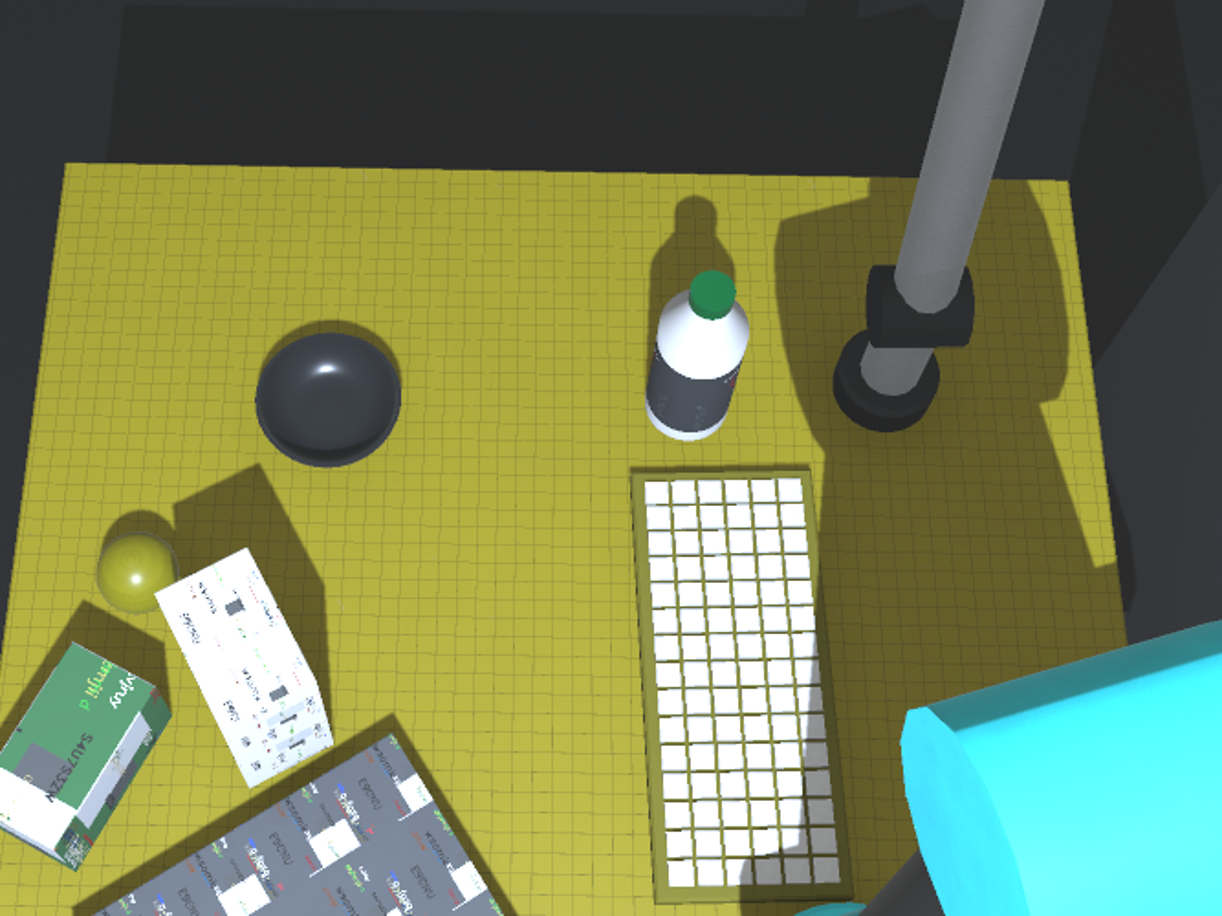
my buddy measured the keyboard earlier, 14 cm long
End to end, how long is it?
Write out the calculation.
Physical span = 14.0 cm (given)
There's nothing to calculate: the length is 14.0 cm.
